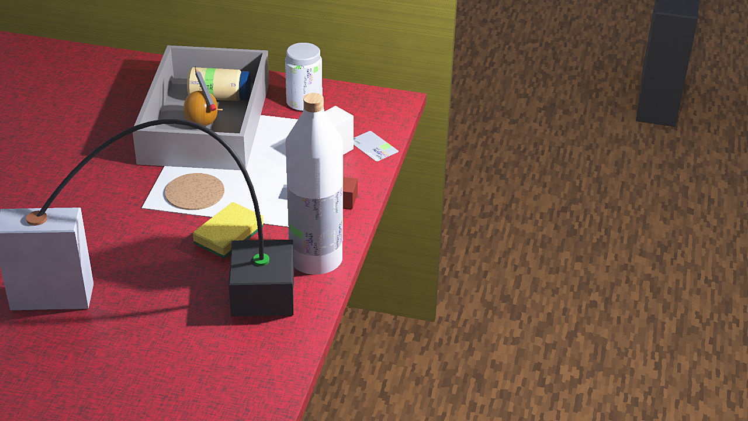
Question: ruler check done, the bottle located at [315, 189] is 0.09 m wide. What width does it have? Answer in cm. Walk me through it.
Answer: True size ≈ 9.0 cm (from the question)
So the width is 9.0 cm.
